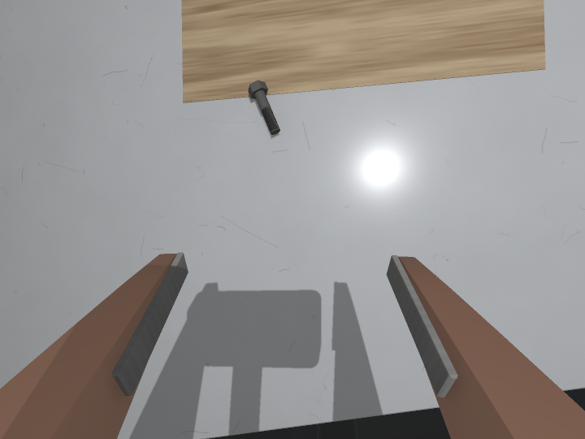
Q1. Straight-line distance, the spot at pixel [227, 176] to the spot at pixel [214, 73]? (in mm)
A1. 82

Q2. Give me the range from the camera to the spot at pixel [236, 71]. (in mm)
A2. 213

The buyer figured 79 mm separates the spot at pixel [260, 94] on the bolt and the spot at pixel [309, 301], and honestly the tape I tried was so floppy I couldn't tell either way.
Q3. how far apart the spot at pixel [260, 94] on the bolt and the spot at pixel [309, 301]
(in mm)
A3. 155

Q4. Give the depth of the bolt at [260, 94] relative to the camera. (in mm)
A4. 199

